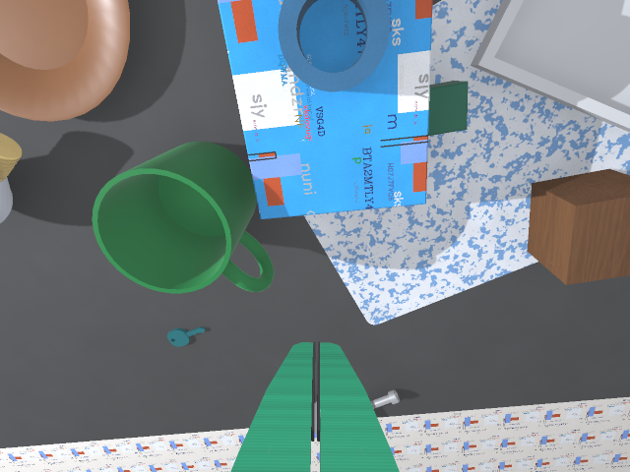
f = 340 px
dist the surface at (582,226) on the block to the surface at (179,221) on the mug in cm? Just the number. 28.6
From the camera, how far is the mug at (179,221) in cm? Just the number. 27.1
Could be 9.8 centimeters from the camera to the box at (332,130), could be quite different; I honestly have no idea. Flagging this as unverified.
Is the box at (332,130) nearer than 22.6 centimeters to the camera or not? yes
